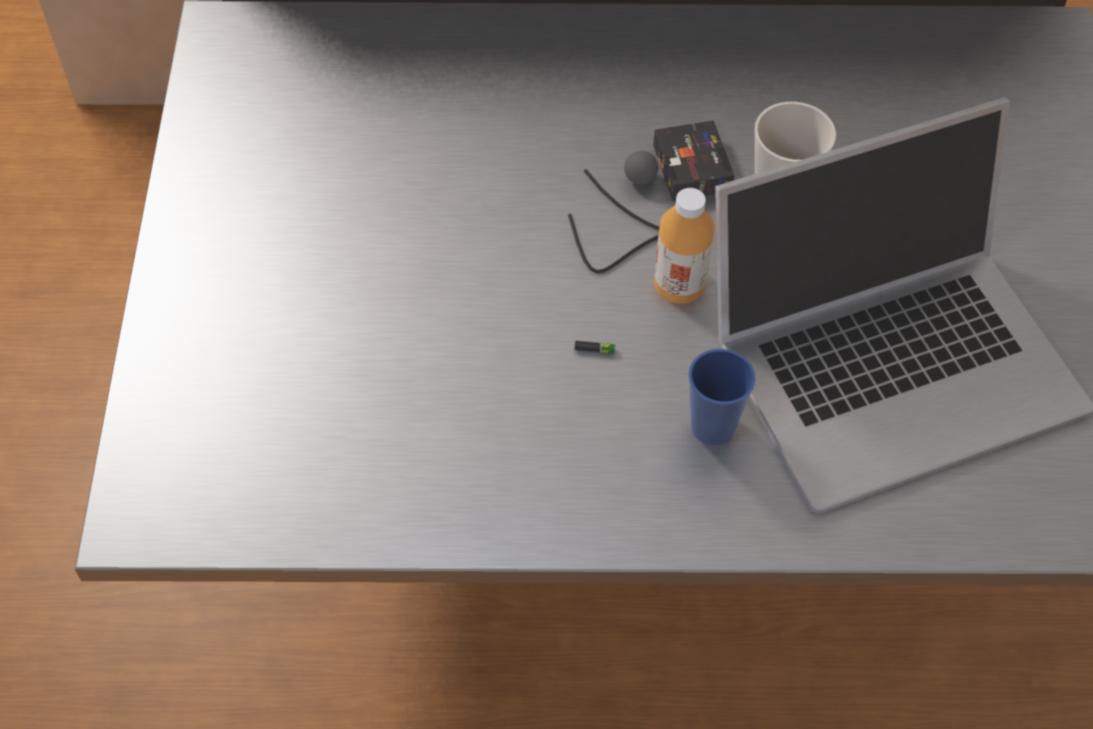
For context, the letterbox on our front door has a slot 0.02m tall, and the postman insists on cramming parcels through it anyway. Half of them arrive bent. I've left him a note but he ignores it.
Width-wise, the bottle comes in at 0.06m.
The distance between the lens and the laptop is 1.69m.
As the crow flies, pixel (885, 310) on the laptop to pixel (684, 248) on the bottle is 0.24m.
